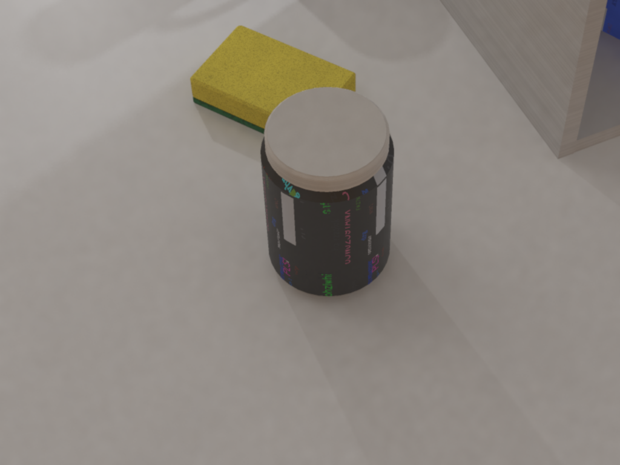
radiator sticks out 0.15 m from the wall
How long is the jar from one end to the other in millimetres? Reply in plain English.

The longest visible dimension of the jar is 150 mm.

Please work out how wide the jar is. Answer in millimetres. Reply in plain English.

The width across the jar works out to 86 mm.

